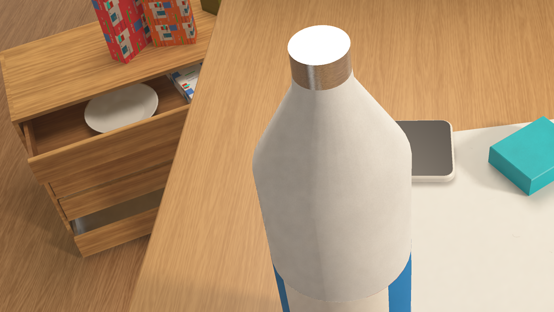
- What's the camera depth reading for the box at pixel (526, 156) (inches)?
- 27 inches
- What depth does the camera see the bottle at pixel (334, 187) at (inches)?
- 15.4 inches
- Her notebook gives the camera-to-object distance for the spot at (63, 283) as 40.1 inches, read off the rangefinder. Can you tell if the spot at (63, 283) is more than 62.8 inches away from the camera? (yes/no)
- No
